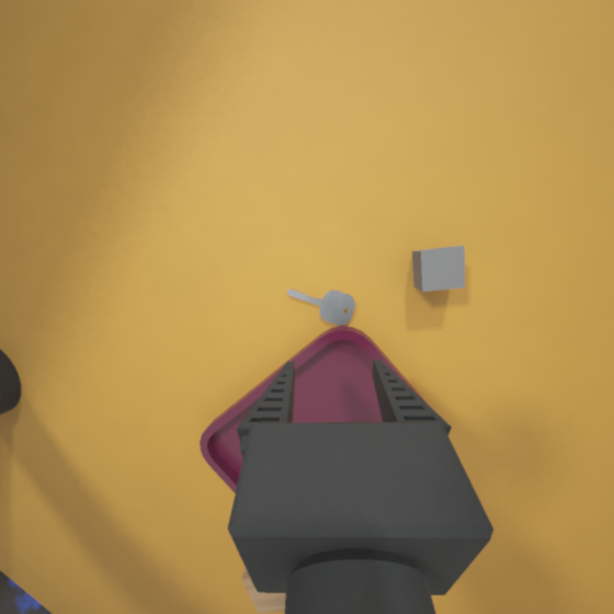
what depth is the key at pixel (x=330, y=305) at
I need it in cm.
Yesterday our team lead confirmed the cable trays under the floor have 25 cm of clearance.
20.5
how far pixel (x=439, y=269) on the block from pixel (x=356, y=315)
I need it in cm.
6.8
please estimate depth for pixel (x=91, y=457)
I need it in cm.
29.1
